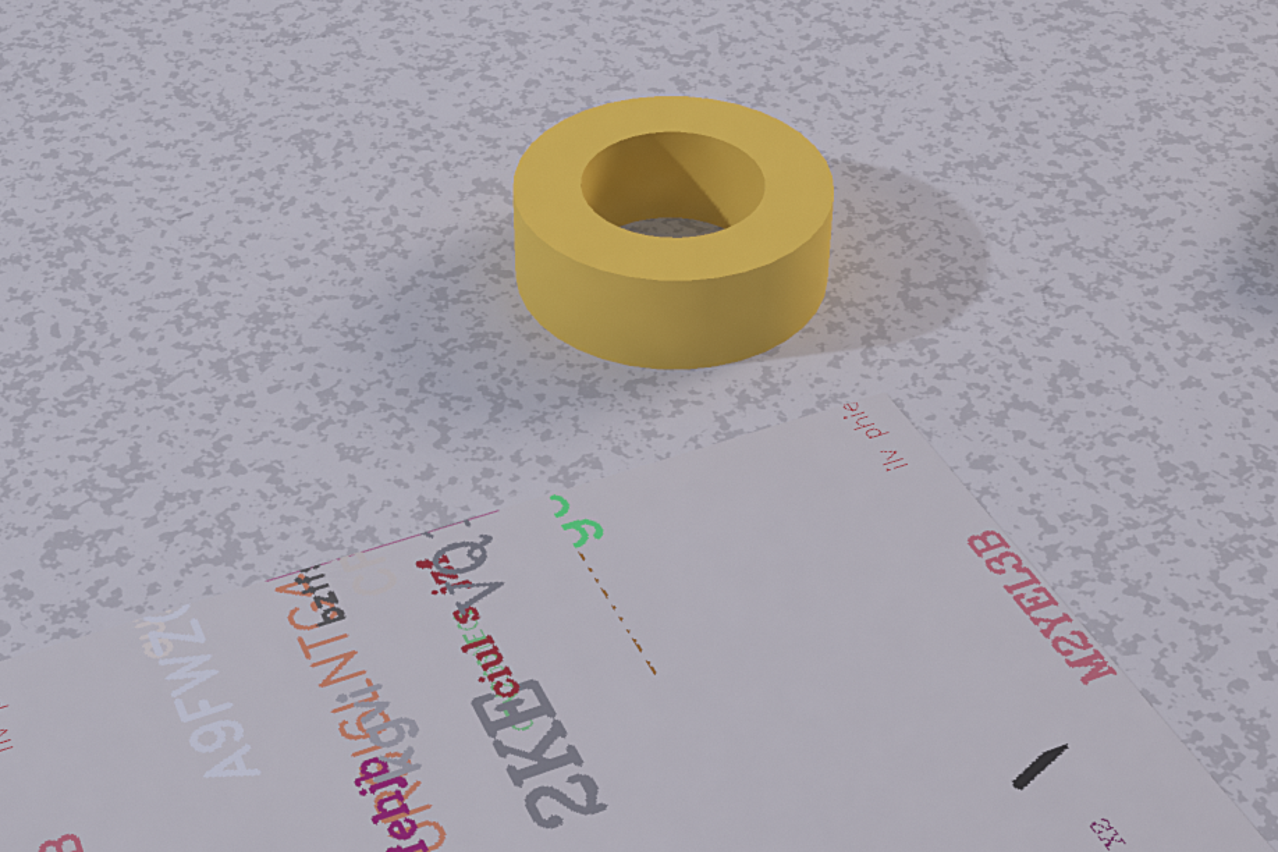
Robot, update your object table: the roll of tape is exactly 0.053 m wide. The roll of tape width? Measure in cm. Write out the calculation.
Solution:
Physical size ≈ 5.3 cm (your figure)
Answer: 5.3 cm
